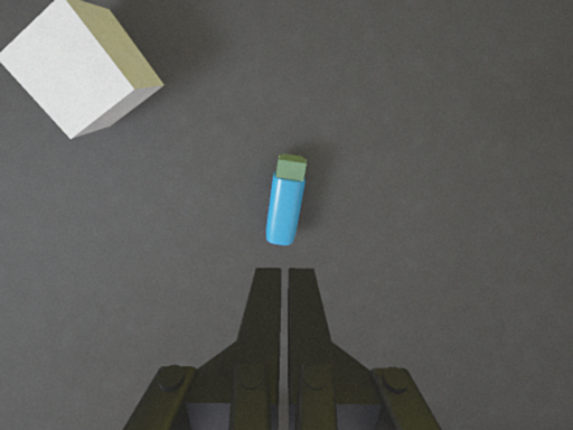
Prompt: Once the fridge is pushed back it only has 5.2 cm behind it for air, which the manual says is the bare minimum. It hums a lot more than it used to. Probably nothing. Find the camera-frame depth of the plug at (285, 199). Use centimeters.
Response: About 16.2 cm.

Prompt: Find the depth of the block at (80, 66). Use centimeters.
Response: About 12.1 cm.

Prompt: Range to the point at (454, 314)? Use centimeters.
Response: About 21.6 cm.

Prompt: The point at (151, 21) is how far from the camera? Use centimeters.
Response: About 14.2 cm.

